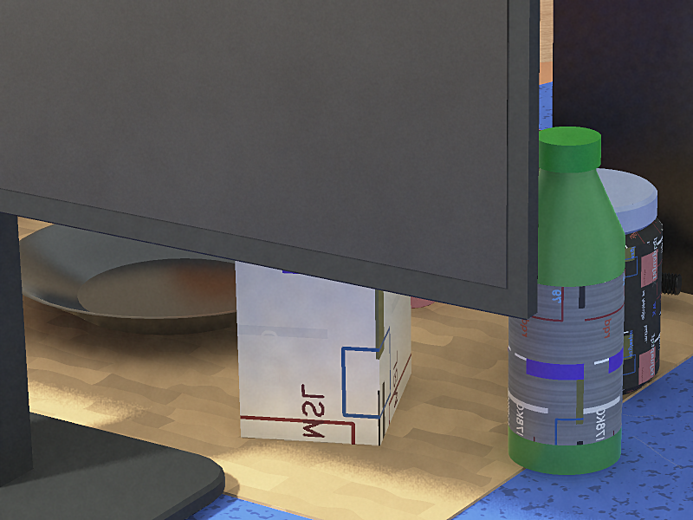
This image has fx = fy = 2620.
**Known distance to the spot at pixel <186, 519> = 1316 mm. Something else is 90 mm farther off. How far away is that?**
1406 mm

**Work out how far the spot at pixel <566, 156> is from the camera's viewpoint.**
1311 mm

